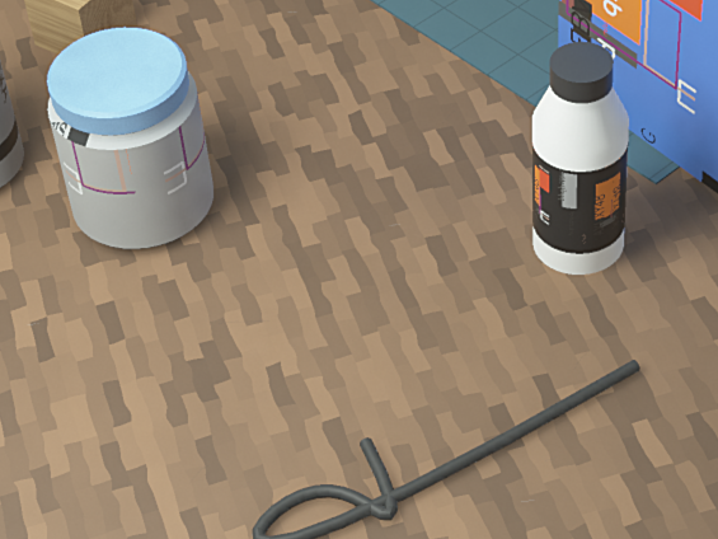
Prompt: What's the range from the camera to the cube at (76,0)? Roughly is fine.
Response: 1.07 m.

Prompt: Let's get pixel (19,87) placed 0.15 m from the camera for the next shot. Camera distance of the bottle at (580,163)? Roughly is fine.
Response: 0.9 m or so.

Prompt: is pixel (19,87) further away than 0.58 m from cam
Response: yes

